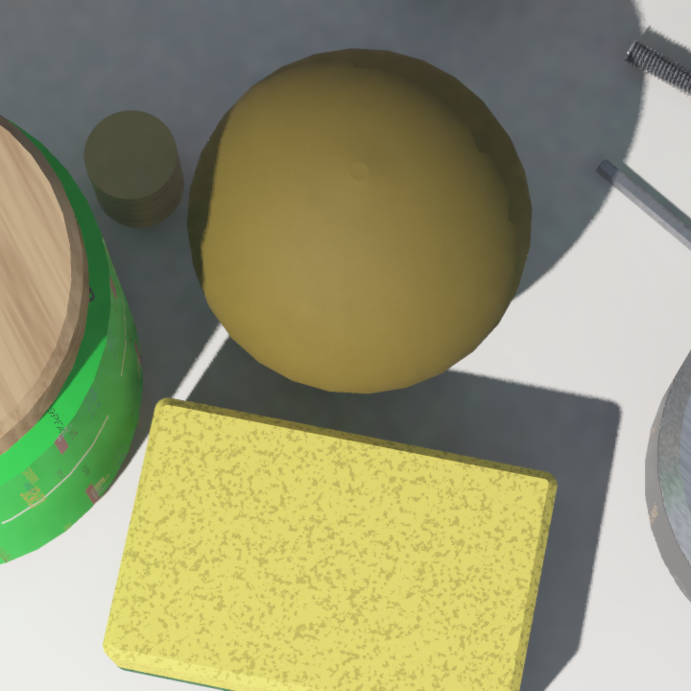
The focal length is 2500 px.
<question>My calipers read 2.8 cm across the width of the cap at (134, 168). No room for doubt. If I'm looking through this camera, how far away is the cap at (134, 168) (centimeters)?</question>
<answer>77</answer>
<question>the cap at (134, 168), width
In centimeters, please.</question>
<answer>2.8</answer>
